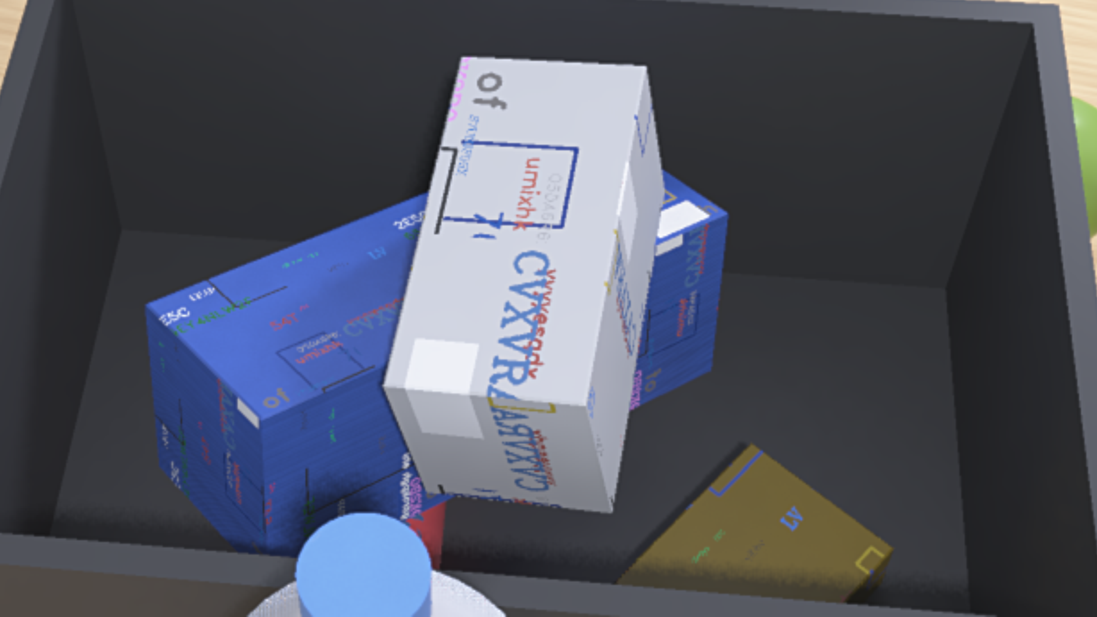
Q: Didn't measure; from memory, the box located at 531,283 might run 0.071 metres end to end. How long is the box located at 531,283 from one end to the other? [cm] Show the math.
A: Distance ≈ 66.8 cm
Edges: (490, 497), (561, 63)
Span in pixels = √((561 − 490)² + (497 − 63)²) = 440 px
Focal length ≈ 2010 px
Actual span = distance × span in pixels / focal length = 66.8 × 440 / 2010 = 14.6 cm
